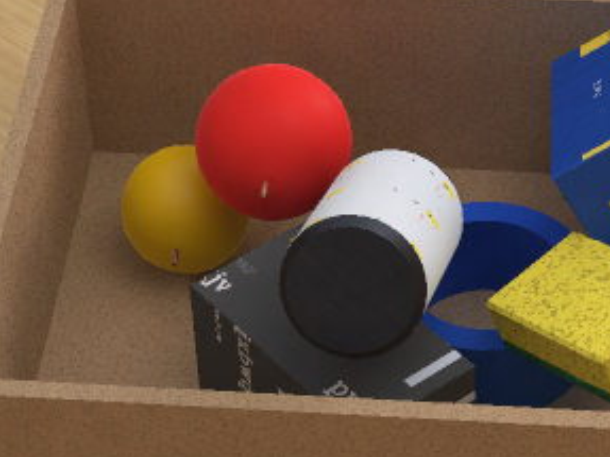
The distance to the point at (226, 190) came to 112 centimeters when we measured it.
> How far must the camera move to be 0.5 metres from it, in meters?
0.62 metres
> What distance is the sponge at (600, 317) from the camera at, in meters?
1.04 metres
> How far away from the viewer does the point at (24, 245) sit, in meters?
1.11 metres
